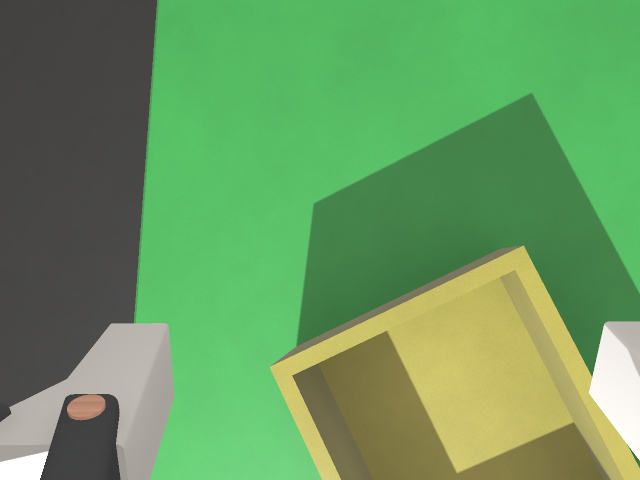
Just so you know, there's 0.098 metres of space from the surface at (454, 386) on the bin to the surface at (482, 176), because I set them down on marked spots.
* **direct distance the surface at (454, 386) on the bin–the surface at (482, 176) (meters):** 0.098
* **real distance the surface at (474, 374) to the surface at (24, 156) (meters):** 1.222
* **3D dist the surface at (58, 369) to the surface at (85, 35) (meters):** 0.686
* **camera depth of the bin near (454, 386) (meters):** 0.279
